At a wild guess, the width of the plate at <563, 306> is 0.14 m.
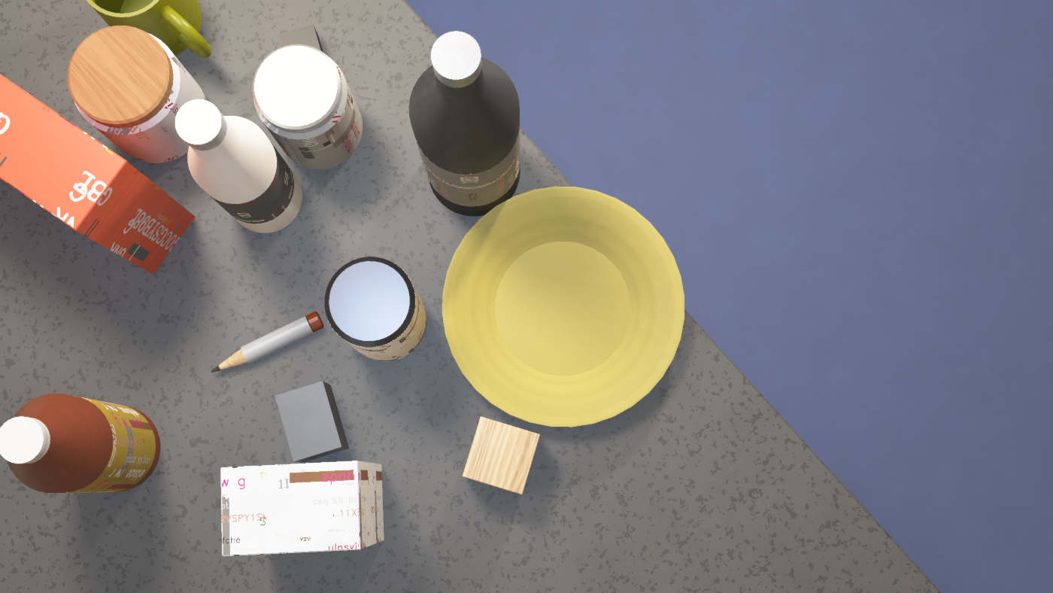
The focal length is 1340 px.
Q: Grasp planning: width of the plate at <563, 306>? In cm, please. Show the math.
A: Distance ≈ 106.8 cm
Edge pixels: (442, 306), (684, 306)
Size in pixels = 684 − 442 = 242 px
Actual size = distance × size in pixels / focal length = 106.8 × 242 / 1340 = 19.3 cm
